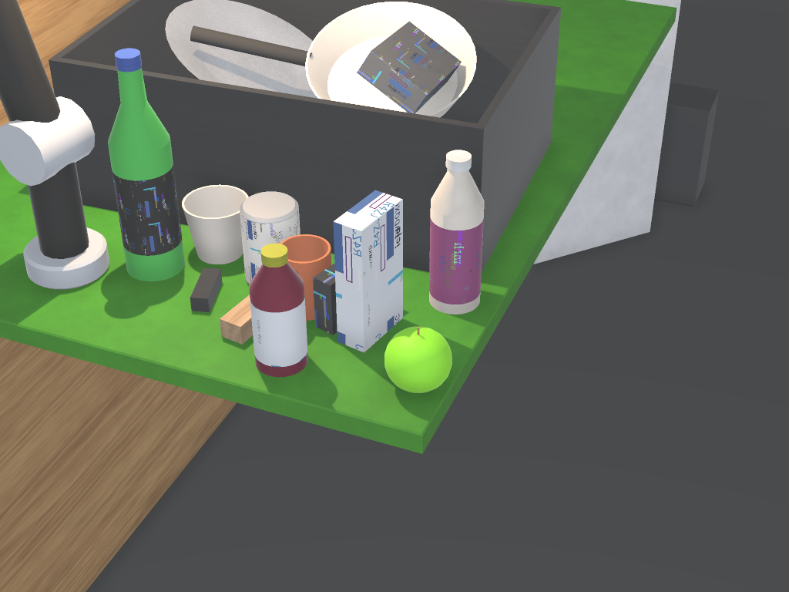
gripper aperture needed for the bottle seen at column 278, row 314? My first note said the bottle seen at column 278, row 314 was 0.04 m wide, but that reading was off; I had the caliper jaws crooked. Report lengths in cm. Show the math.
Depth ≈ 142.4 cm
Endpoints: (251, 311), (304, 308)
Size in the image = √((304 − 251)² + (311 − 308)²) = 53 px
Focal length ≈ 1250 px
True size = depth × size in the image ÷ focal length = 142.4 × 53 ÷ 1250 = 6.0 cm
